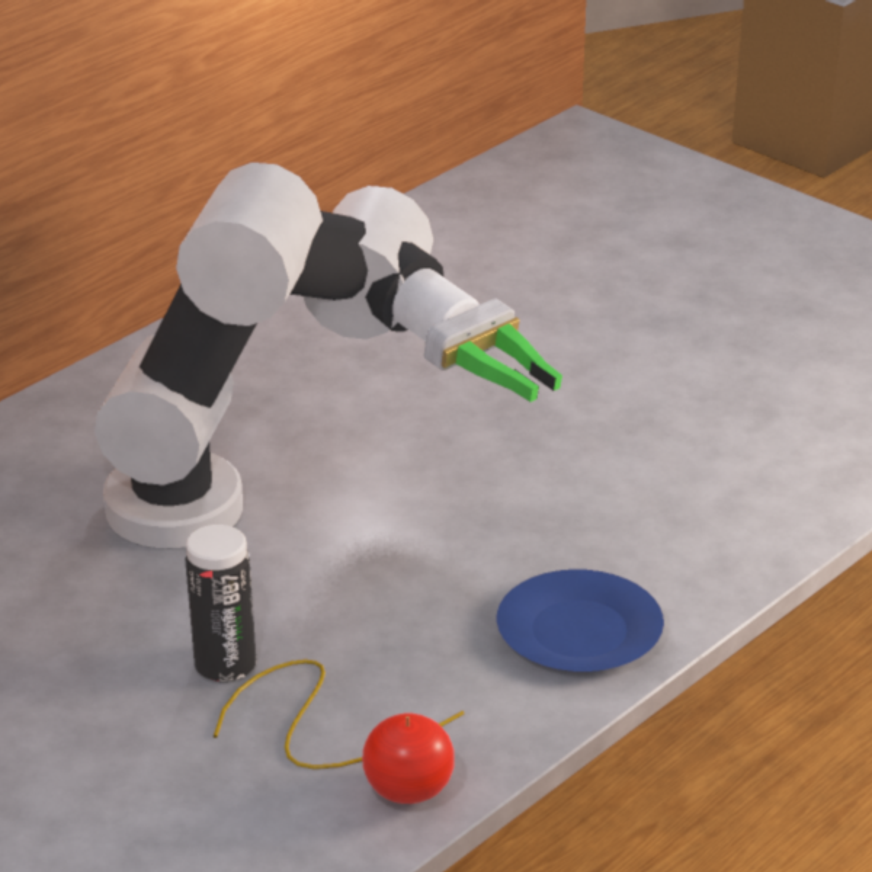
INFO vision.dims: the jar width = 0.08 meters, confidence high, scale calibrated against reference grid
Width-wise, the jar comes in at 0.08 meters.
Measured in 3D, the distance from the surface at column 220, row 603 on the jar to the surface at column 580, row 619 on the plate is 0.51 meters.
